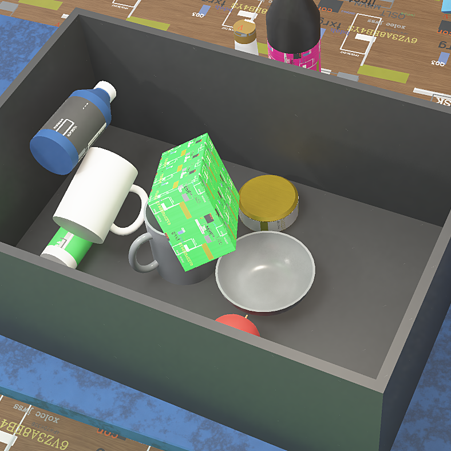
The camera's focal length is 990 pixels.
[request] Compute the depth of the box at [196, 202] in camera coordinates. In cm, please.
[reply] Approx. 109.7 centimeters.
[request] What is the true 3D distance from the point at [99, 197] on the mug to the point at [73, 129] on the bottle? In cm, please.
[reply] Approx. 9.4 centimeters.
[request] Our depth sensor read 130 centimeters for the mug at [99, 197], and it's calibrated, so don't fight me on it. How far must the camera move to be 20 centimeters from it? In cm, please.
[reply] 110 centimeters.
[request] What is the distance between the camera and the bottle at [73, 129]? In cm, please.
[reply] Approx. 129.2 centimeters.
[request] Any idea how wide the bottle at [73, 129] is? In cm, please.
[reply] Approx. 6.4 centimeters.
